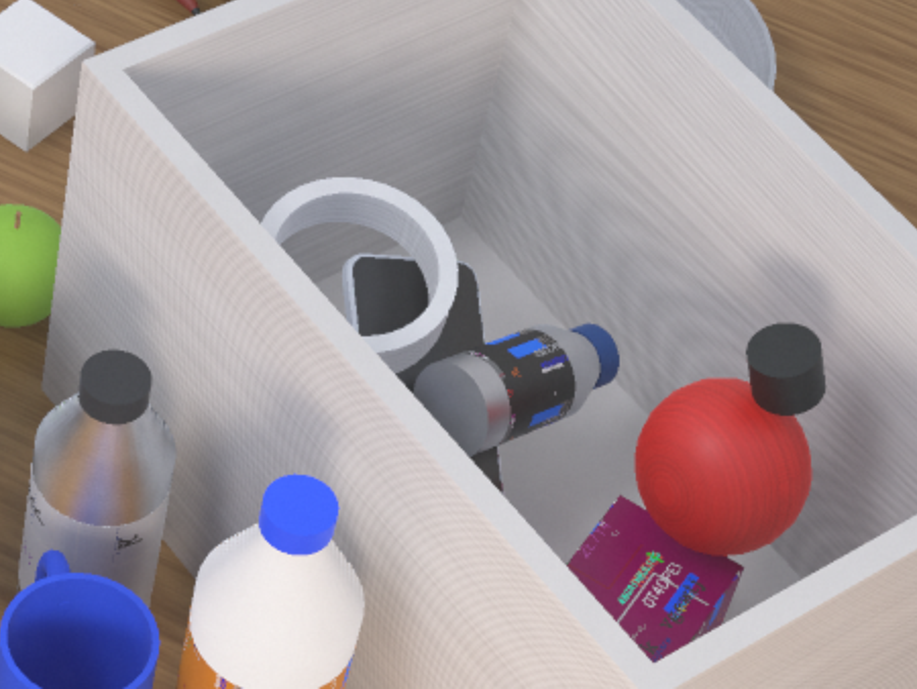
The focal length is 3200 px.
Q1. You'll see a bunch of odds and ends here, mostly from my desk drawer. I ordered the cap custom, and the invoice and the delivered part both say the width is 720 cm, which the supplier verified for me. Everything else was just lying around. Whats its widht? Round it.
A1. About 3 cm, going by the photo. Is 720 cm a typo?

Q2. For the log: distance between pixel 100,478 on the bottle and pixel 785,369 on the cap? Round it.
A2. about 29 cm

